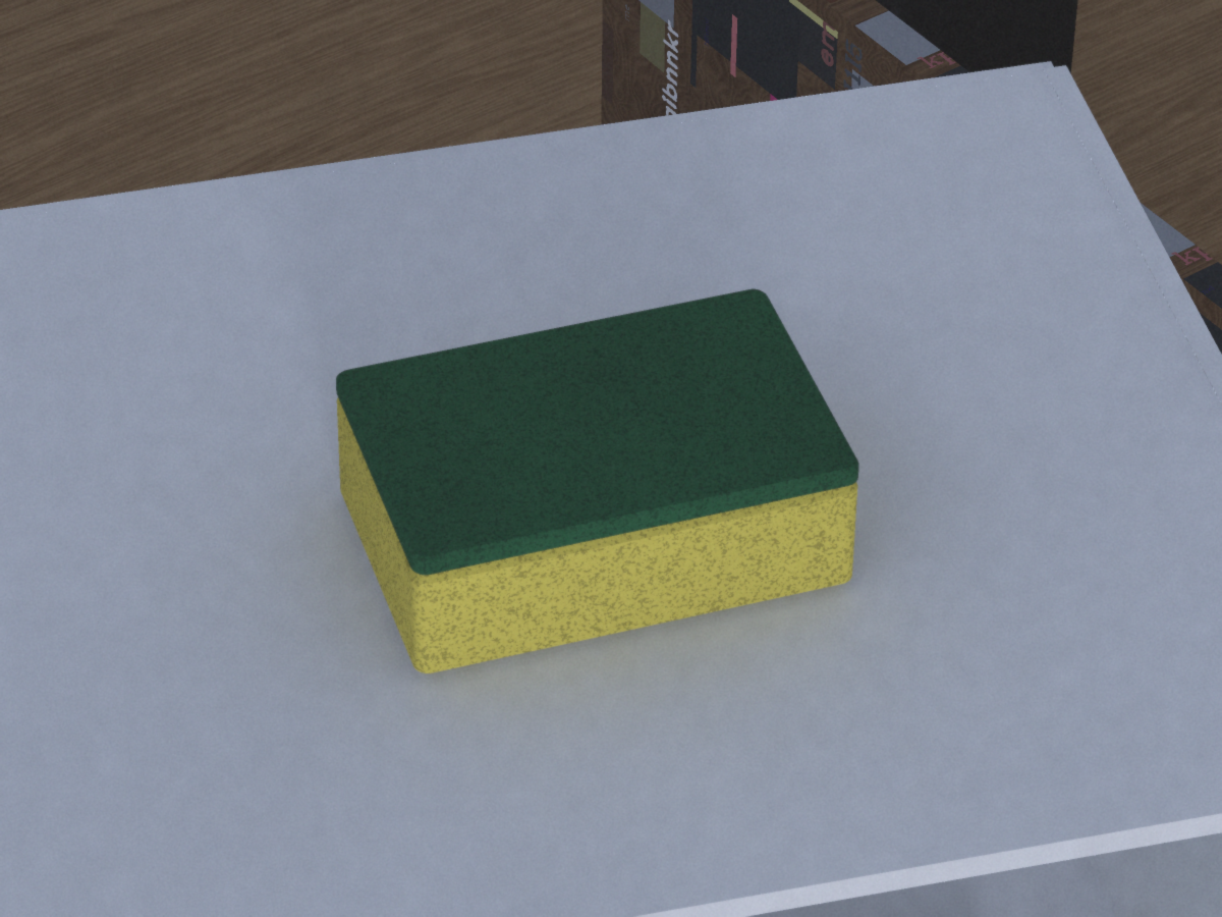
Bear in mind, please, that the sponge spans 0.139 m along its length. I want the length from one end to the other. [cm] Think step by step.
True span = 13.9 cm, as given
So the length is 13.9 cm.
